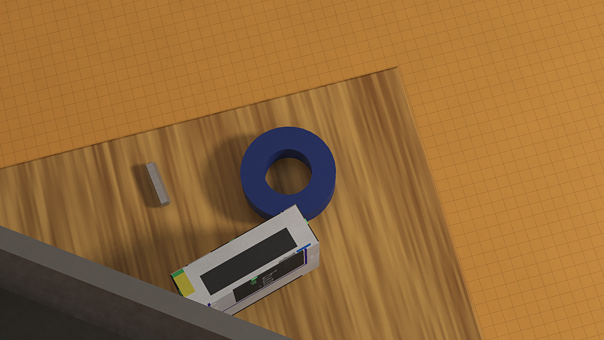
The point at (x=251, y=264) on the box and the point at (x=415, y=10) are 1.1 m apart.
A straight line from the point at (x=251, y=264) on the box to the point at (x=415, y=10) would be 1.1 m long.
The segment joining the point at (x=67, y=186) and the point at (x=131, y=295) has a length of 0.27 m.
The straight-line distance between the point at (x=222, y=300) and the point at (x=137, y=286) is 0.15 m.
